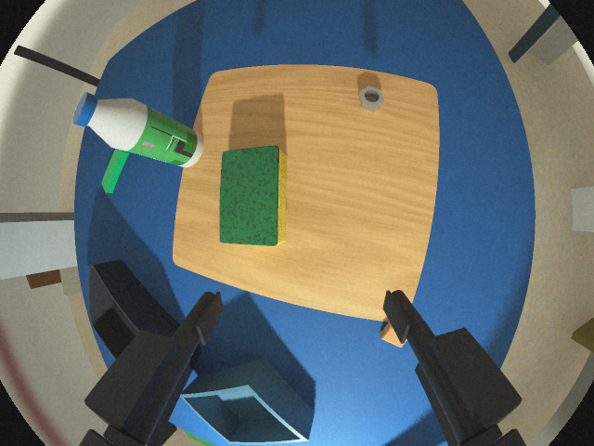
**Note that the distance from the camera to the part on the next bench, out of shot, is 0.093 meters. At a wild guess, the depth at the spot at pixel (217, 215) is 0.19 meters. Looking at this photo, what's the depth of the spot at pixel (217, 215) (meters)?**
Roughly 0.248 meters

